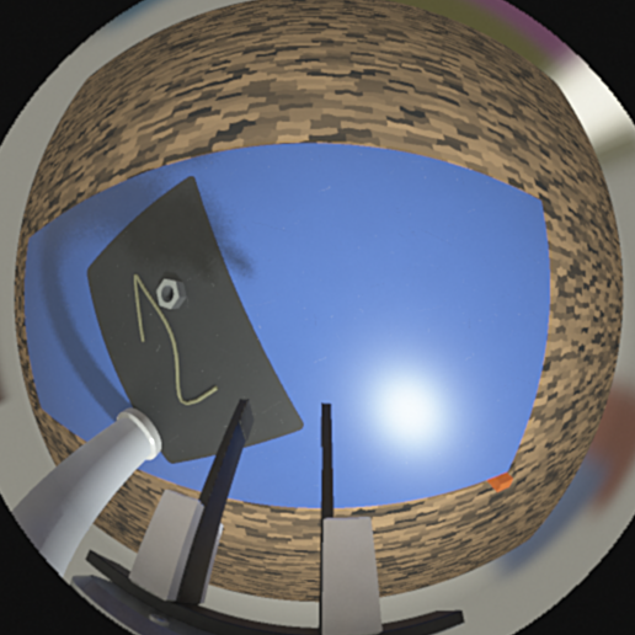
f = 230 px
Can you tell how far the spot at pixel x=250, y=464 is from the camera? About 26.3 cm from the camera.
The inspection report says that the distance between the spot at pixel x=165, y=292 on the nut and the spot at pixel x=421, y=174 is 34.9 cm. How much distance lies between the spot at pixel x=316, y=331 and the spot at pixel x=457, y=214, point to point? It comes to 22.9 cm.
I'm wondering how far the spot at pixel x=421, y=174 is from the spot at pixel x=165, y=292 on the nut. It's 34.9 cm.
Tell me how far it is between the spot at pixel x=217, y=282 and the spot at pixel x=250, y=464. I get 24.6 cm.
